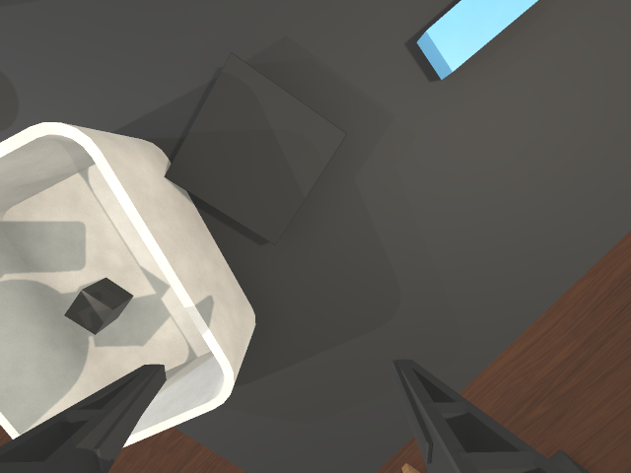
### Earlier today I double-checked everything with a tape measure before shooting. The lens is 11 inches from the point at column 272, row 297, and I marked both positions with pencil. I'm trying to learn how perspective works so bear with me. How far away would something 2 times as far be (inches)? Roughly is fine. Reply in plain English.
It works out to 22 inches.

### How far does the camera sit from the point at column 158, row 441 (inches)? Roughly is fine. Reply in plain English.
That's 50 inches.

